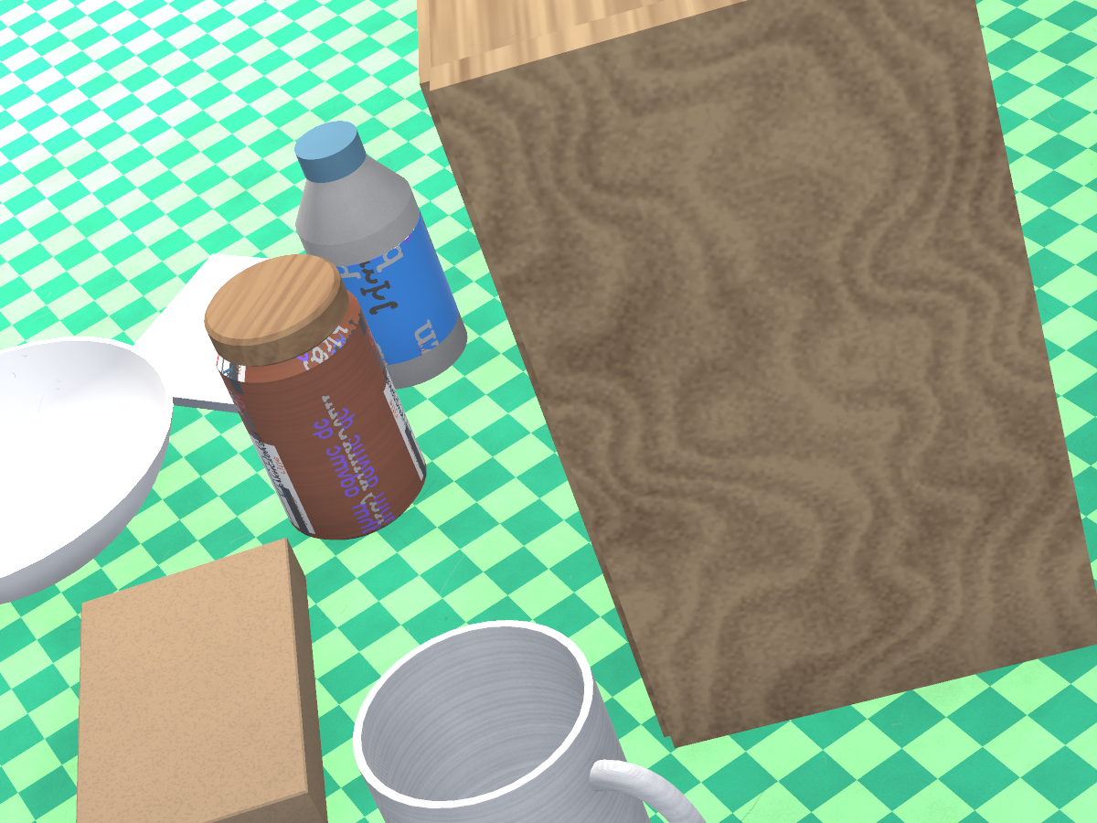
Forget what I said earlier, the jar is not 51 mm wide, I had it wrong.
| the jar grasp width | 65 mm |
